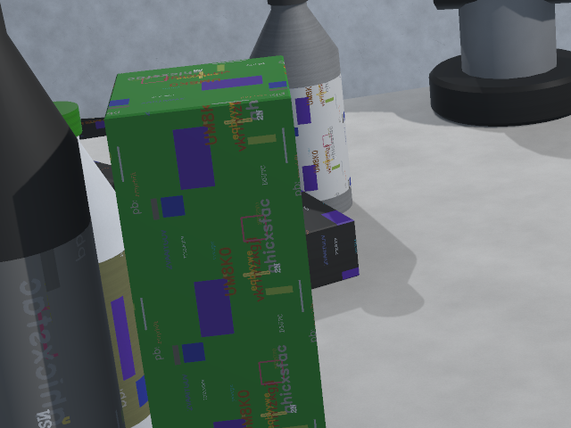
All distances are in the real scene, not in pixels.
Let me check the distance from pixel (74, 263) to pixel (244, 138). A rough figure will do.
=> Around 10 centimeters.
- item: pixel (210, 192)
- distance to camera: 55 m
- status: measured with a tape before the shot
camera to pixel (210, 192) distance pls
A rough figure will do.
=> I think there's been a mix-up: it looks like 55 centimeters, not 55 m.
